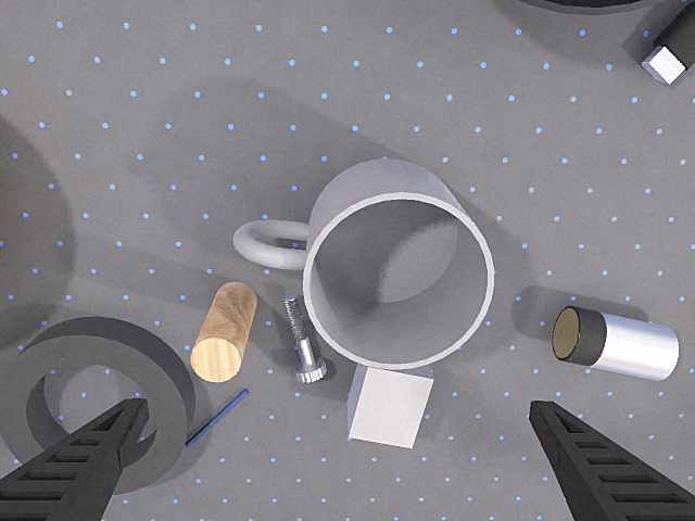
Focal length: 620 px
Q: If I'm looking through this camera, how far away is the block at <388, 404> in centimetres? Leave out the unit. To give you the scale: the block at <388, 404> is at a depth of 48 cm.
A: 48
